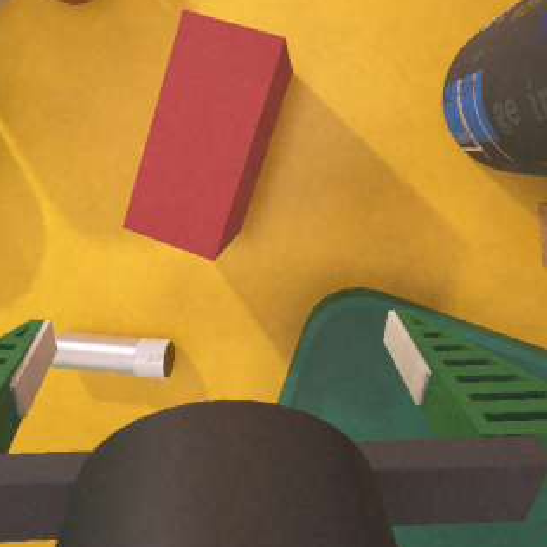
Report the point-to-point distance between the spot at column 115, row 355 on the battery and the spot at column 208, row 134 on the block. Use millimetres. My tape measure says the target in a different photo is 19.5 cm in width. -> 144 millimeters
